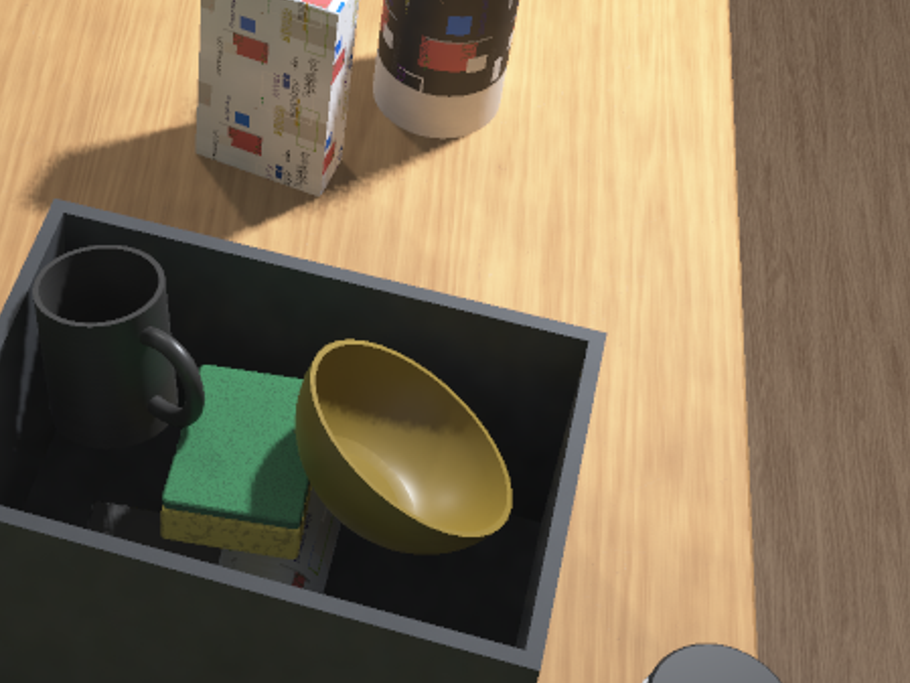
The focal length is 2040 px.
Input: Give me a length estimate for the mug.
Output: 0.105 m end to end.
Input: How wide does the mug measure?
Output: I'd put it at 0.069 m.
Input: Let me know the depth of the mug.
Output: Estimated at 1.024 m.
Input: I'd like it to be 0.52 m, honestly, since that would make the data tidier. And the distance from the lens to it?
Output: Somewhere near 1.024 m.
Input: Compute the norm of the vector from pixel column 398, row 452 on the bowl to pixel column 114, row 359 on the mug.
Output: Roughly 0.158 m in a straight line.
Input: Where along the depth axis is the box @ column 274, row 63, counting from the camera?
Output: Estimated at 1.273 m.
